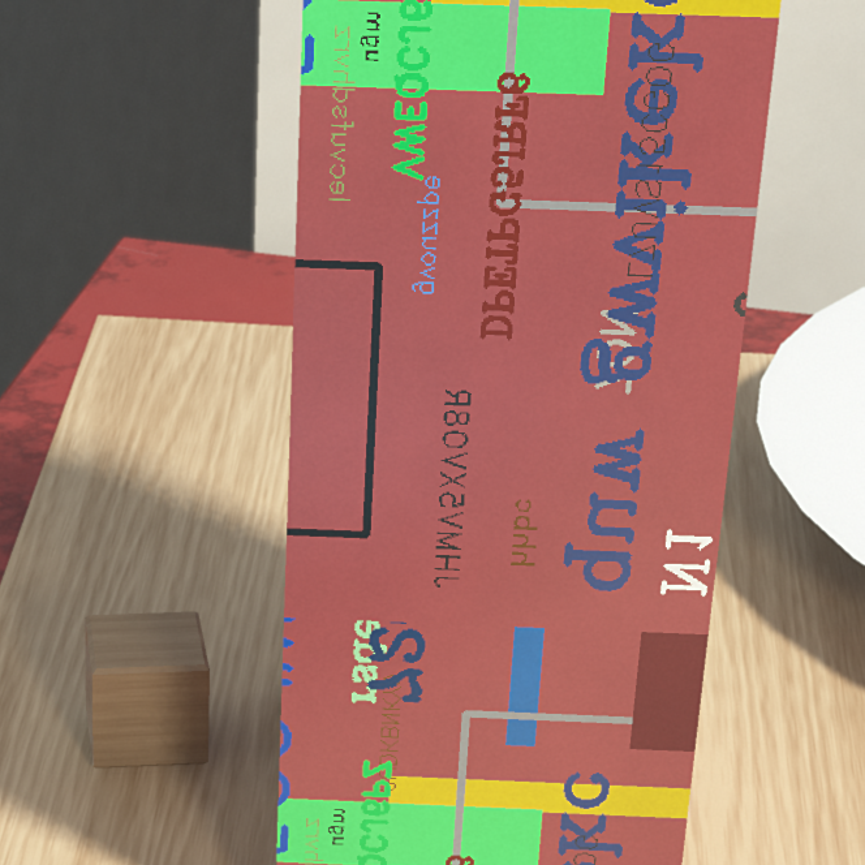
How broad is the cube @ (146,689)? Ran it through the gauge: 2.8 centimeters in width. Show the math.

Actual size ~ 2.8 cm (given)
There's nothing to calculate: the width is 2.8 cm.
